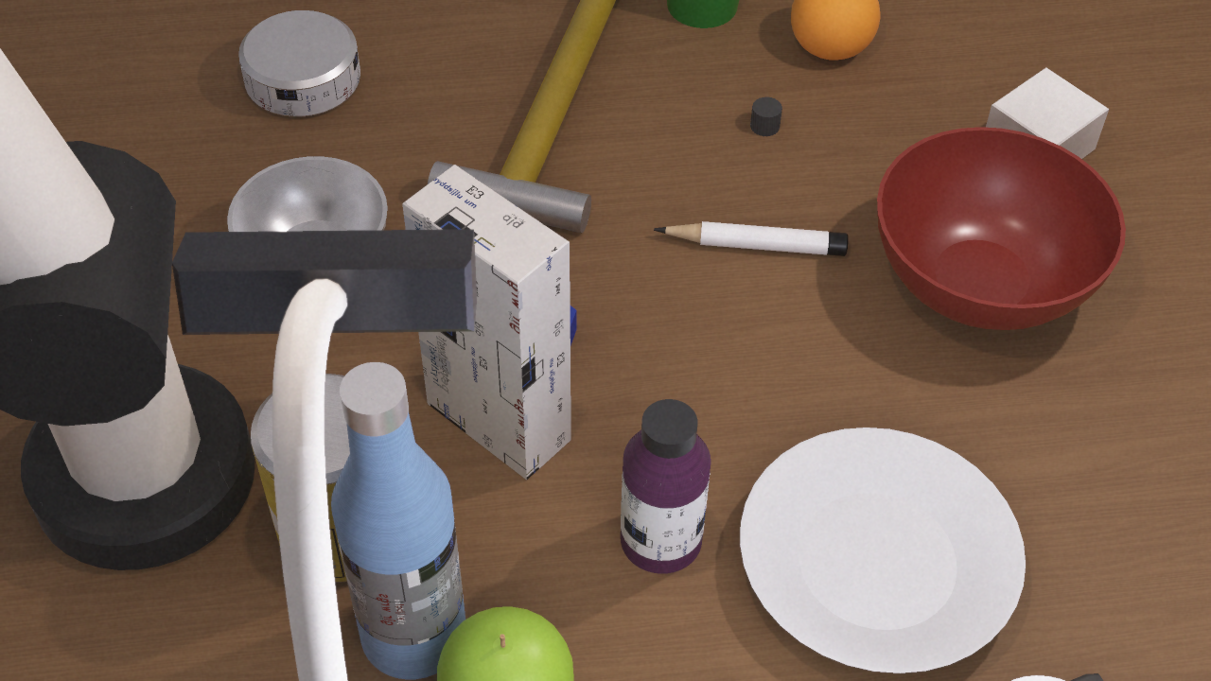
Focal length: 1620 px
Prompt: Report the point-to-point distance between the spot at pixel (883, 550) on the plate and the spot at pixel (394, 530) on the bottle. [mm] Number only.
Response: 314

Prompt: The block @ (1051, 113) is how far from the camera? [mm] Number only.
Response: 1129

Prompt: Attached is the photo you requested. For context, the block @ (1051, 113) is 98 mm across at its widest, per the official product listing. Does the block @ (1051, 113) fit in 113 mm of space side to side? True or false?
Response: true

